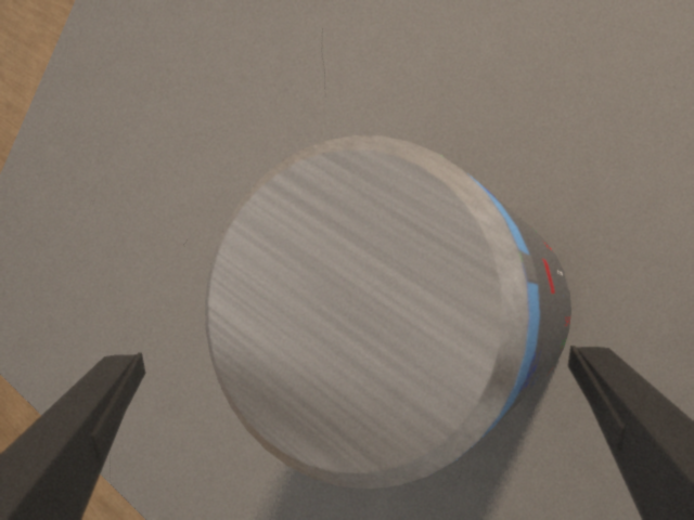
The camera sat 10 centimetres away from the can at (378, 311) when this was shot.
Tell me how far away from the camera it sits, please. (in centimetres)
10 centimetres.

